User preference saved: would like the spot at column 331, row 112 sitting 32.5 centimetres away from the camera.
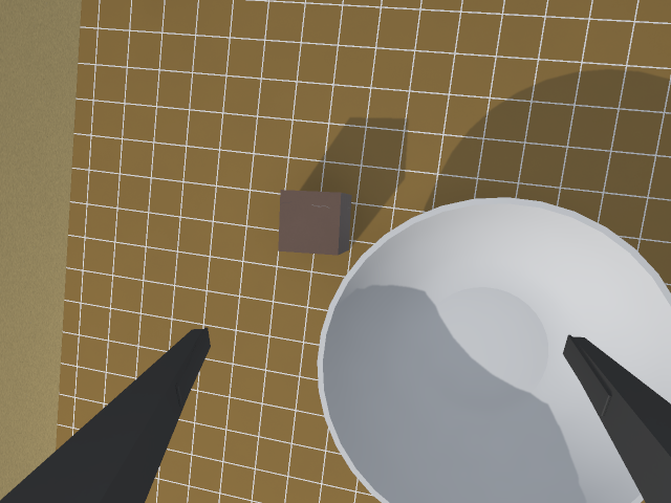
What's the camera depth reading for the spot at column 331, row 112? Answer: Roughly 28.3 centimetres.
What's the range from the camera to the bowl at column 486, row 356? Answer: Roughly 27.2 centimetres.
